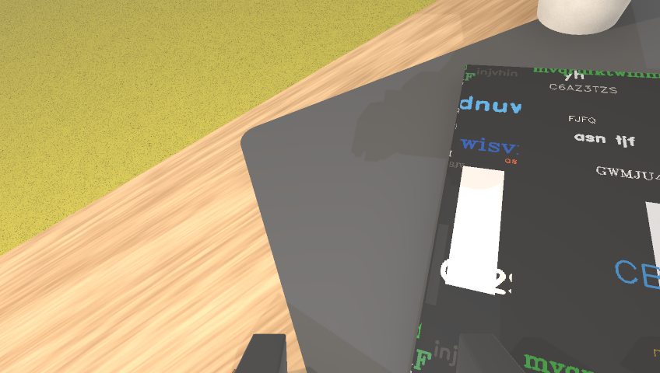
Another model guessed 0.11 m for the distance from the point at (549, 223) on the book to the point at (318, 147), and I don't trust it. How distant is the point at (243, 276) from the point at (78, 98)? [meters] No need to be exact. ~1.99 m
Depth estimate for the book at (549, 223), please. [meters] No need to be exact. ~0.18 m
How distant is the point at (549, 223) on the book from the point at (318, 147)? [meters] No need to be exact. ~0.14 m
